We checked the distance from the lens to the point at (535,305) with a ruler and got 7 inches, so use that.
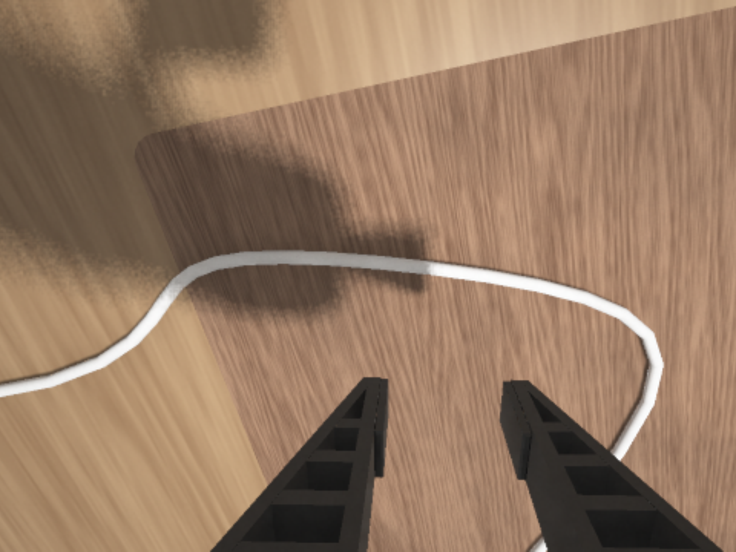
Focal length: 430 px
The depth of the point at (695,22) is 5 inches.
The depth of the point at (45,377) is 8 inches.
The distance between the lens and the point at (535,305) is 7 inches.
